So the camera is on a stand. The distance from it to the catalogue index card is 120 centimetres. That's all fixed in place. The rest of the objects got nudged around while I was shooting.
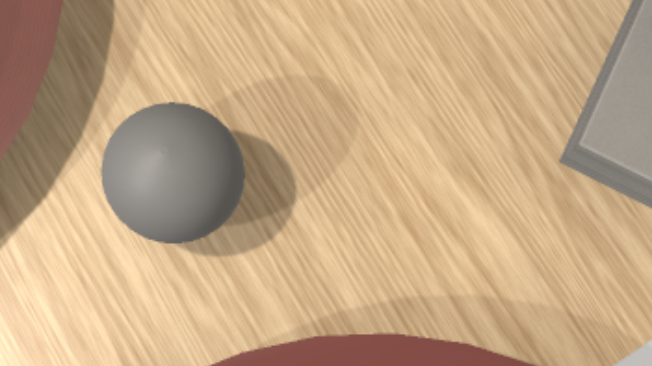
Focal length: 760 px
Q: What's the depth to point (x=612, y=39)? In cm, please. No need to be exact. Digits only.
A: 26
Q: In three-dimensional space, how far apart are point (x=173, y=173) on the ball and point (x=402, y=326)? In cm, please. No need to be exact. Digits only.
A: 8
